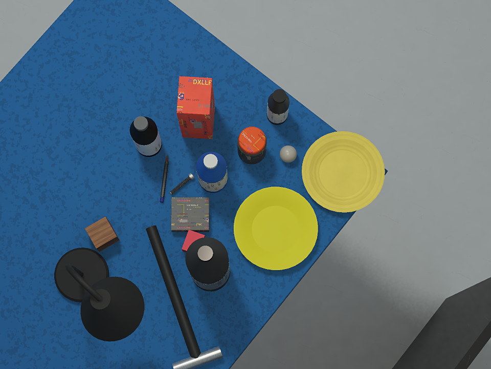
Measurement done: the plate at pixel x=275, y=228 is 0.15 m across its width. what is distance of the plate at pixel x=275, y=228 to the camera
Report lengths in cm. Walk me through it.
Physical size = 15.0 cm (as stated)
Edge pixels: (233, 228), (317, 228)
Size in pixels = 317 - 233 = 84 px
Focal length: about 1000 px
Depth = focal length * physical size / size in pixels = 1000 * 15.0 / 84 = 178.6 cm
